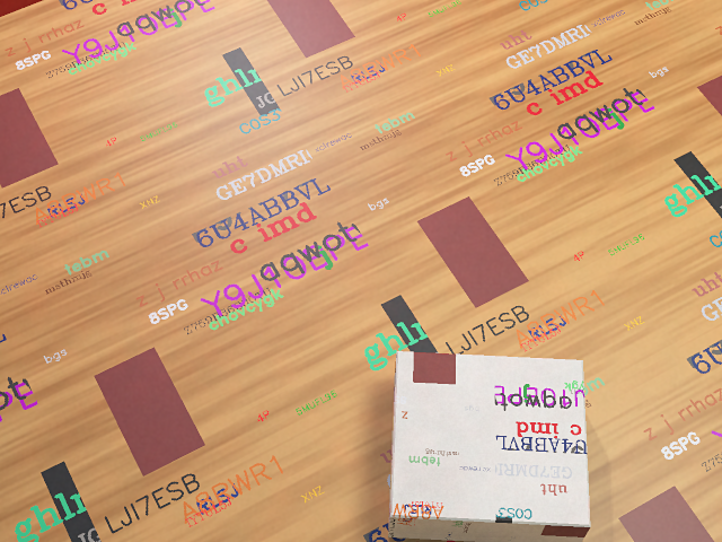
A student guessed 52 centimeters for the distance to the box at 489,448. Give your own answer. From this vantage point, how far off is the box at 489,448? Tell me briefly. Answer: Depth: 49 centimeters.
